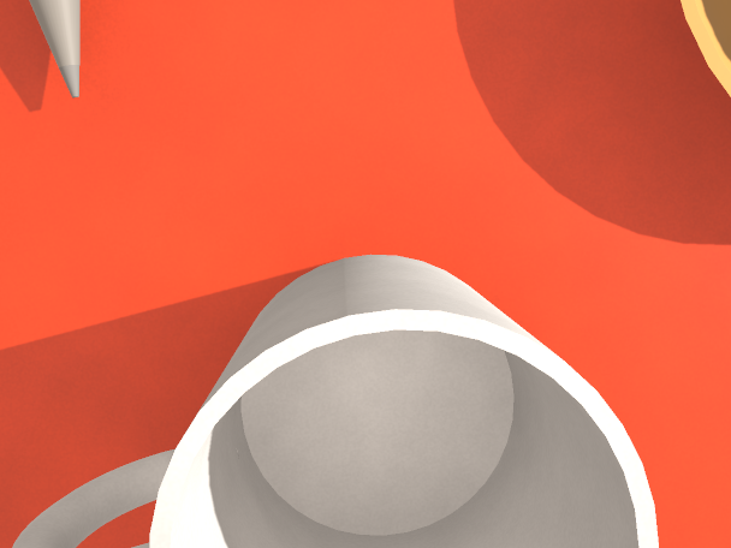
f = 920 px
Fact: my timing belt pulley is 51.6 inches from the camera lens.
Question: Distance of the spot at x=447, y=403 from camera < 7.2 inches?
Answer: nope

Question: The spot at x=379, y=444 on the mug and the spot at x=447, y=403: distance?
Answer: 0.8 inches

